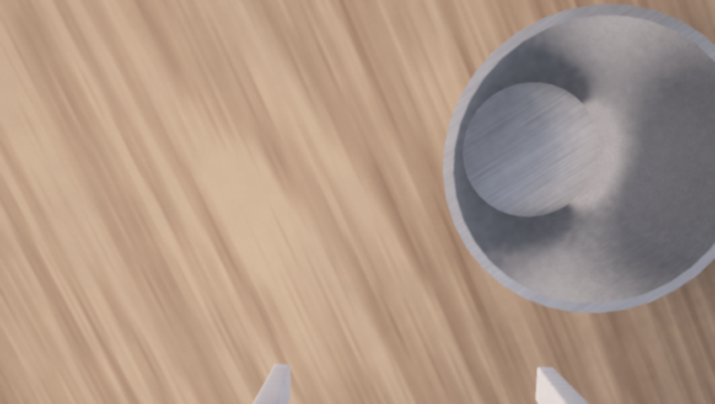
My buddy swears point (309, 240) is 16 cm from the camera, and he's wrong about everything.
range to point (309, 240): 24 cm
